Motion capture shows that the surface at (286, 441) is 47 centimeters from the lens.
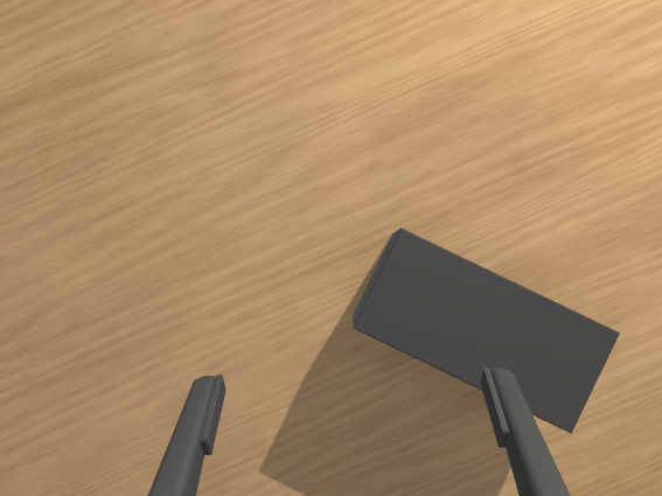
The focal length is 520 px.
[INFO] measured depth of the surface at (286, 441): 47 centimeters.
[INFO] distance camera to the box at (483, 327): 38 centimeters.
